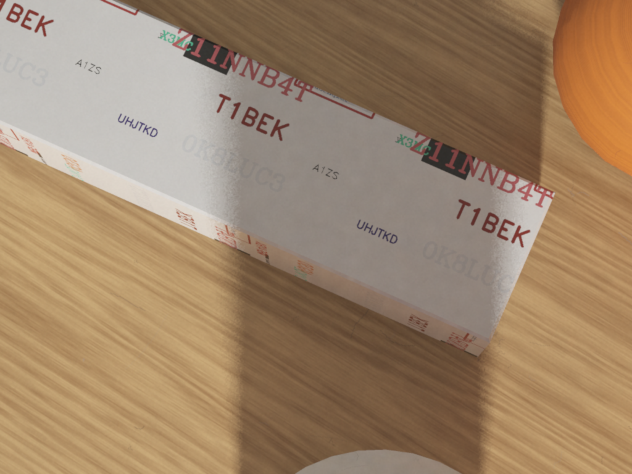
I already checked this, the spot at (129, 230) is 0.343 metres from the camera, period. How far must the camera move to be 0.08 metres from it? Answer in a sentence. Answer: It works out to 0.263 metres.
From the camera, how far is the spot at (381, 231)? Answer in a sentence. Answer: Seen from the camera, the spot at (381, 231) lies at a depth of 0.318 metres.
